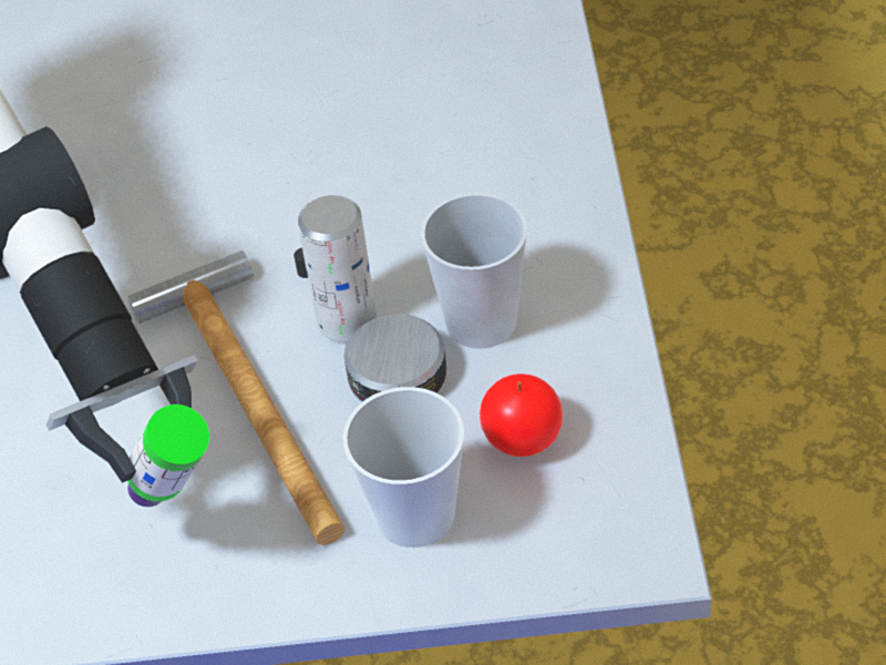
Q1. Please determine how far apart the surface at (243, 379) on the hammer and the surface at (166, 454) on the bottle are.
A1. Straight line: 0.23m.

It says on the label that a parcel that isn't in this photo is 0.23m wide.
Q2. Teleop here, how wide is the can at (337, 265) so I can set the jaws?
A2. About 0.05m.

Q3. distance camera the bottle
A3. Depth: 1.22m.

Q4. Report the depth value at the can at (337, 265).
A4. 1.42m from the camera.

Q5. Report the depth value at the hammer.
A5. 1.44m or so.

